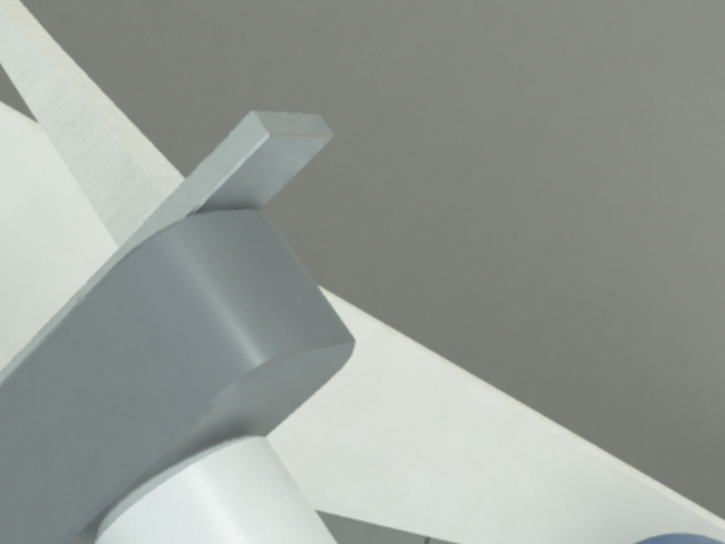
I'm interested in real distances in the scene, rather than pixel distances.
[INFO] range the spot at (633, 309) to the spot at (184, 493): 1.163 m
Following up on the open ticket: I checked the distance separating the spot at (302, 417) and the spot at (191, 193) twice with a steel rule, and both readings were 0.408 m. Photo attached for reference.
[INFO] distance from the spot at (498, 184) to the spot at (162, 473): 1.13 m
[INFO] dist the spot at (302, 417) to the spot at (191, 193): 0.408 m
